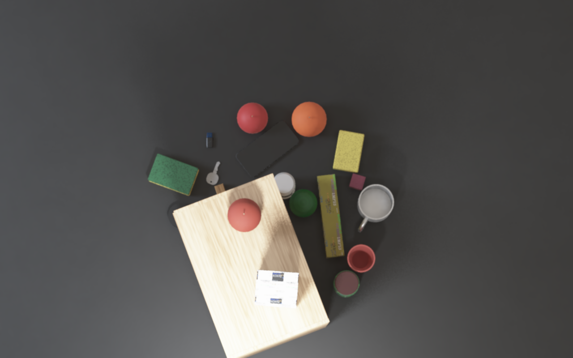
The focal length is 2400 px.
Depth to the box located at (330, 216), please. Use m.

About 5.69m

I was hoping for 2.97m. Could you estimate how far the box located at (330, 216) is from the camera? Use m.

About 5.69m

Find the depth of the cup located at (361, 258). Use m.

About 5.72m

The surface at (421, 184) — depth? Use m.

About 5.74m

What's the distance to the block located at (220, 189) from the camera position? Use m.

About 5.71m

